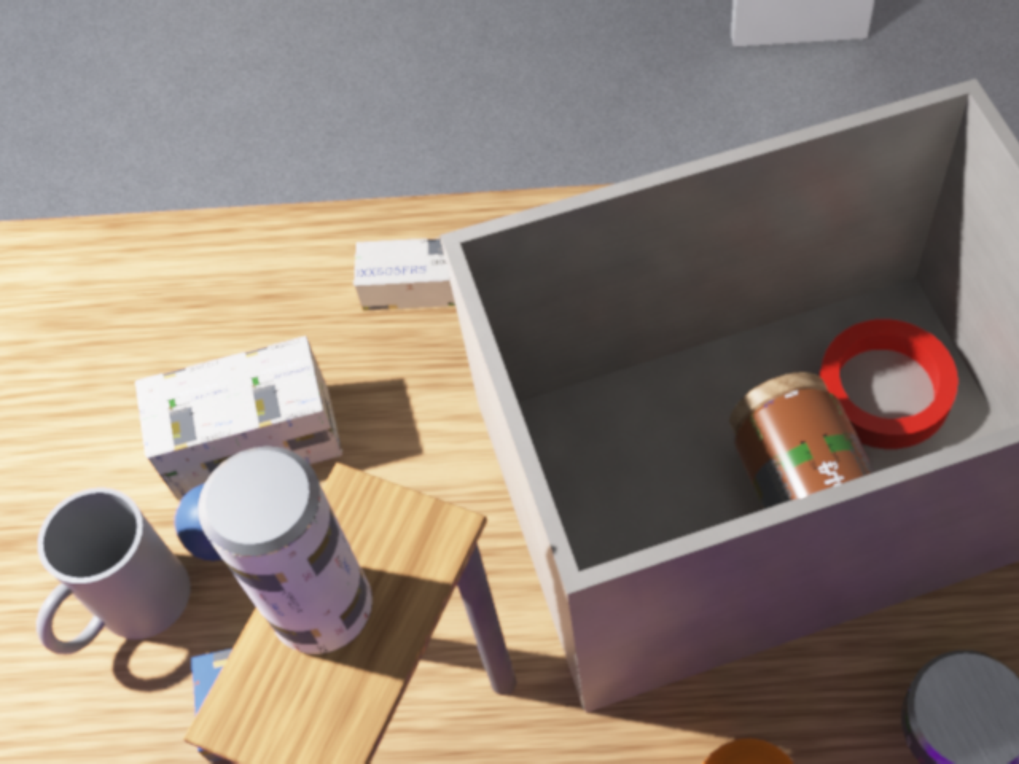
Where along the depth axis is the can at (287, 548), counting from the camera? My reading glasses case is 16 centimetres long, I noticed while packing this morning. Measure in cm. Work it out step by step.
Real size ≈ 5.1 cm
Edges: (236, 576), (340, 524)
Size in the image = sqrt((340 - 236)^2 + (576 - 524)^2) = 116 px
Focal length ≈ 1330 px
Depth = focal length * real size / size in the image = 1330 * 5.1 / 116 = 58.5 cm
